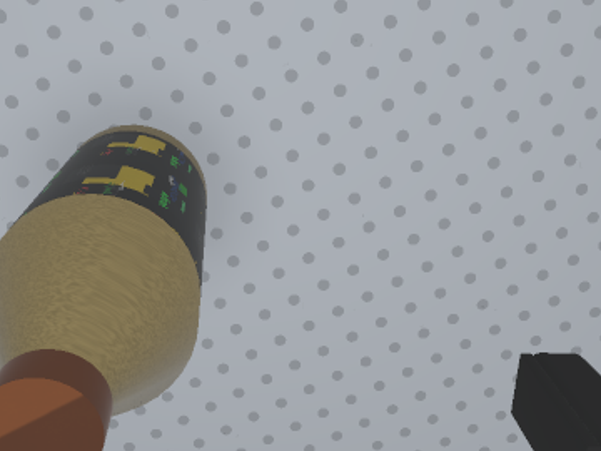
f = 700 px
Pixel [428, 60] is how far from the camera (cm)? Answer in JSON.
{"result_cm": 33.2}
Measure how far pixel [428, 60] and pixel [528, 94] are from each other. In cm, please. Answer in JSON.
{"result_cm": 5.2}
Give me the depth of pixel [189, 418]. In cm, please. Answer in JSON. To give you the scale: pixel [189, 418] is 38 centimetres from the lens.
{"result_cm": 38}
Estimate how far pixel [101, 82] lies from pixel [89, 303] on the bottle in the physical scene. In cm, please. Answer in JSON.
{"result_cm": 16.4}
